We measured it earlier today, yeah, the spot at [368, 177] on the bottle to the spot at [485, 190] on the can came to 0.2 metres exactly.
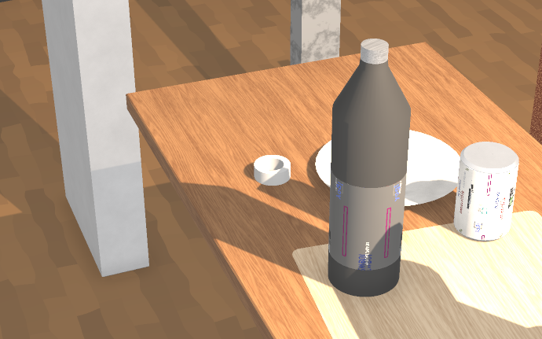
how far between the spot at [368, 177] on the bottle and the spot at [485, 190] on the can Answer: 0.2 metres
